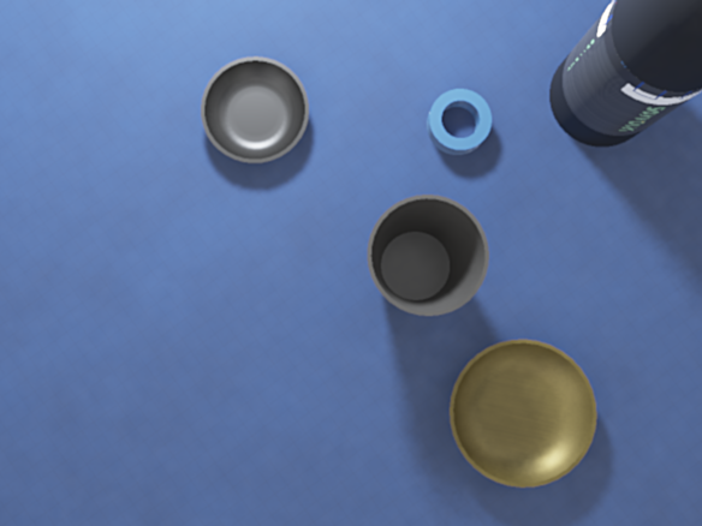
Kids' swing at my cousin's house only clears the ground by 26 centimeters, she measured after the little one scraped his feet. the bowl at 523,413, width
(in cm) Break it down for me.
Depth ≈ 69.8 cm
Endpoints: (450, 413), (595, 413)
Apparent size = 595 − 450 = 145 px
Focal length ≈ 870 px
True size = depth × apparent size ÷ focal length = 69.8 × 145 ÷ 870 = 11.6 cm
